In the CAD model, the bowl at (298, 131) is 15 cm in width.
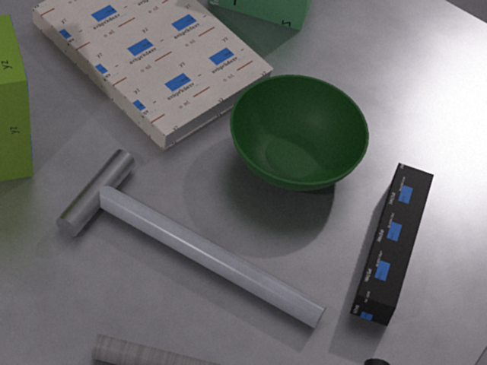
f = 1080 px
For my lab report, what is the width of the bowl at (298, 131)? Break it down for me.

True size = 15.0 cm, as given
Answer: 15.0 cm
